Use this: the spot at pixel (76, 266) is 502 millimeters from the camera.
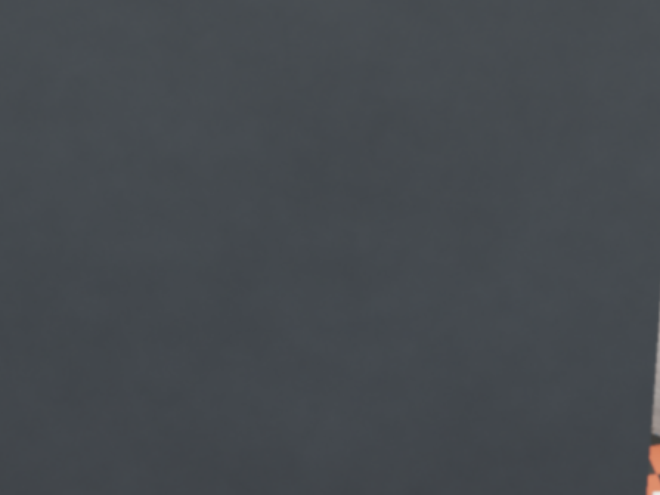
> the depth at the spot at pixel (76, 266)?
That's 502 millimeters.
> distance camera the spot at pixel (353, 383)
532 millimeters from the camera.
